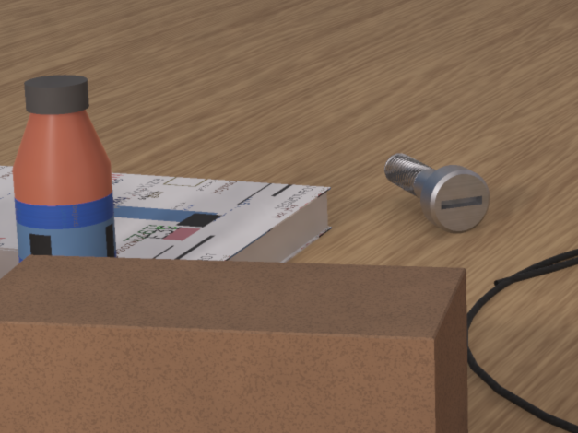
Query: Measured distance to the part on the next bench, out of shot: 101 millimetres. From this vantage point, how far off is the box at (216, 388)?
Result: Around 755 millimetres.
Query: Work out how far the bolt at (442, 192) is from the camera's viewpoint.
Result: Around 1134 millimetres.
